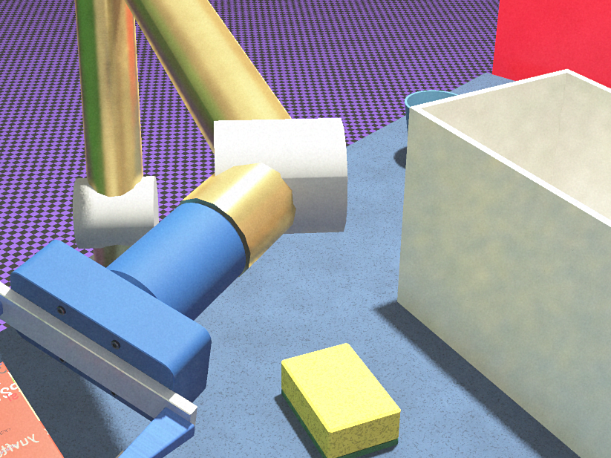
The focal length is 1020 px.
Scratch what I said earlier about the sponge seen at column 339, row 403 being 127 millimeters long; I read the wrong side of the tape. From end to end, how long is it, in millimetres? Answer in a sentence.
The overall length of the sponge seen at column 339, row 403 works out to 106 millimeters.

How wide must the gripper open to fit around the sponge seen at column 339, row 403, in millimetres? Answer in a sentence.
The sponge seen at column 339, row 403 has a width of 75 millimeters.

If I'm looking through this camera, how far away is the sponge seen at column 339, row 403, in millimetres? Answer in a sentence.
The distance between the lens and the sponge seen at column 339, row 403 is 857 millimeters.

